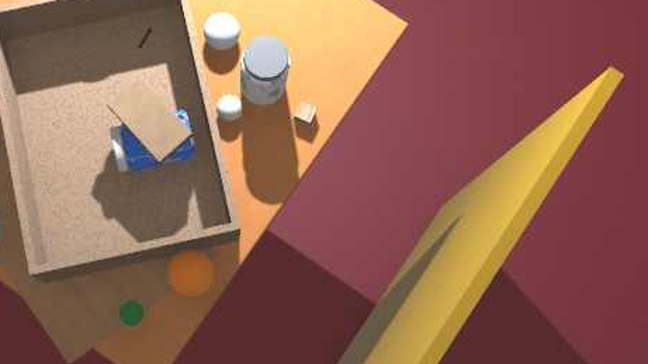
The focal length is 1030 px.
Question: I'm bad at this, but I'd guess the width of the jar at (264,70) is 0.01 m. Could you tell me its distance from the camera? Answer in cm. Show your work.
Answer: Real span ~ 6.7 cm
Endpoints: (241, 70), (287, 70)
Span in the image = 287 - 241 = 46 px
Depth = focal length * real span / span in the image = 1030 * 6.7 / 46 = 150.0 cm
